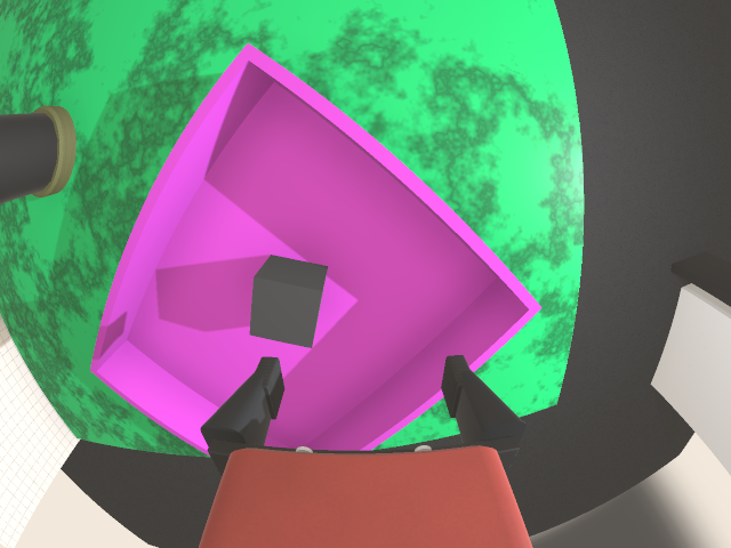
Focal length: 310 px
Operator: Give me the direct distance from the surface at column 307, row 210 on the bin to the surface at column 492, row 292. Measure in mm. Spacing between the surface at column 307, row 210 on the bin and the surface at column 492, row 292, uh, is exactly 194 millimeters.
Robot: 194 millimeters
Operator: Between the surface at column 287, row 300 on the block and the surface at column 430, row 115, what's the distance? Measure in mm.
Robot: about 199 millimeters
